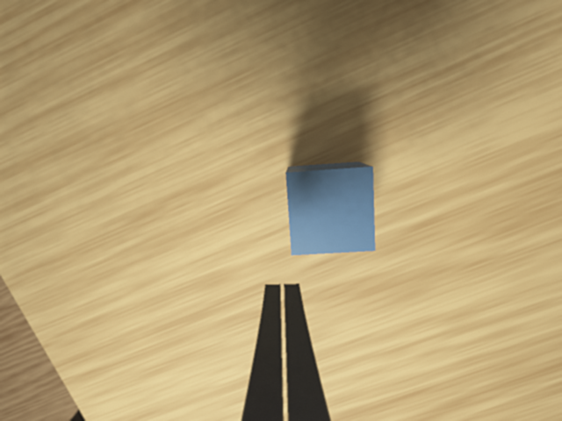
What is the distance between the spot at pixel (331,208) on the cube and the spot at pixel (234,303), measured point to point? 3.3 inches
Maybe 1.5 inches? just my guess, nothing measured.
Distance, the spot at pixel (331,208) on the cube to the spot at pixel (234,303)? 3.3 inches
